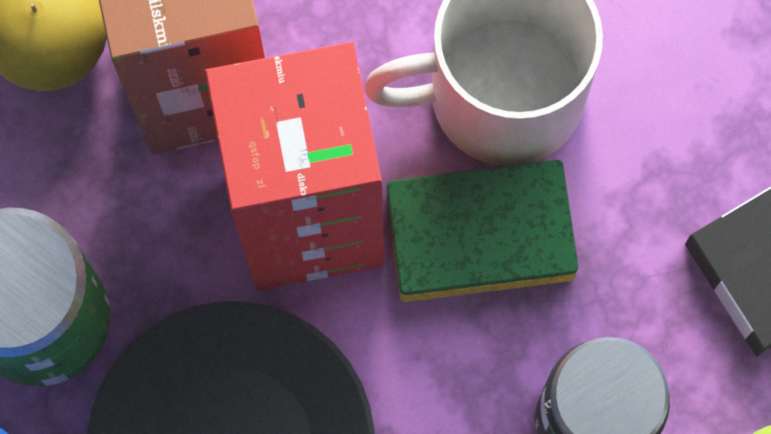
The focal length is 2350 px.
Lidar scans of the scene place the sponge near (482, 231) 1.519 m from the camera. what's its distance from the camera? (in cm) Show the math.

Distance from the camera = 151.9 cm (given)
So the depth is 151.9 cm.
